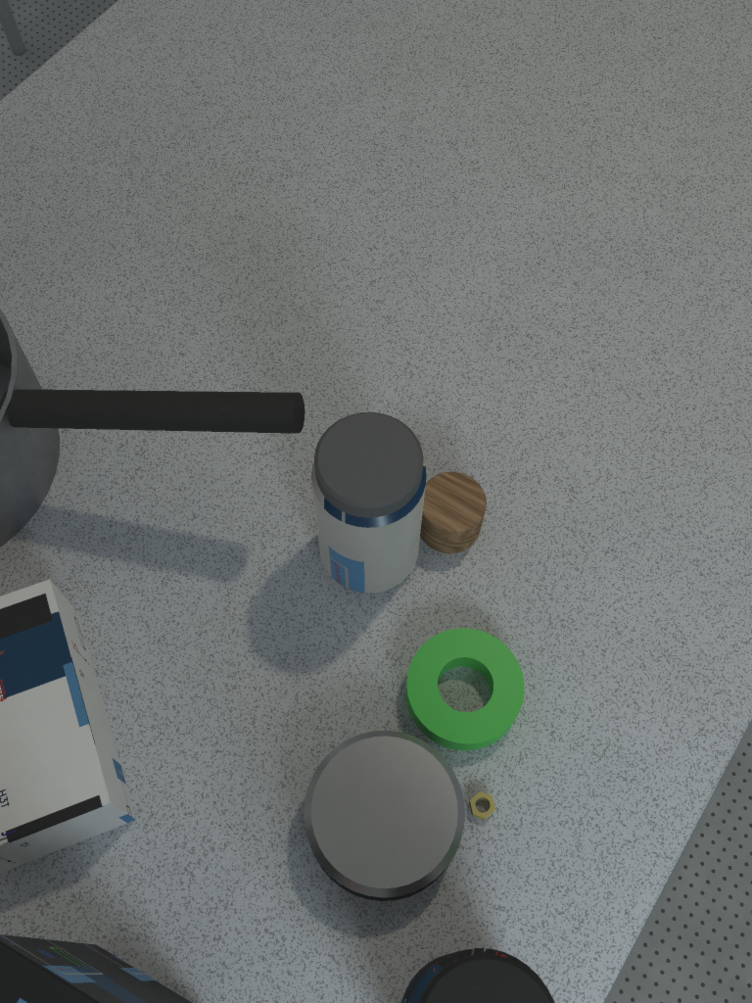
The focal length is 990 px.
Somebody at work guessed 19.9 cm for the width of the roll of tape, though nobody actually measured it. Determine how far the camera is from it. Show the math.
True size ≈ 6.6 cm
Opposite edges: (411, 663), (516, 715)
Size in pixels = √((516 − 411)² + (715 − 663)²) = 117 px
Distance = focal length × true size / size in pixels = 990 × 6.6 / 117 = 55.8 cm
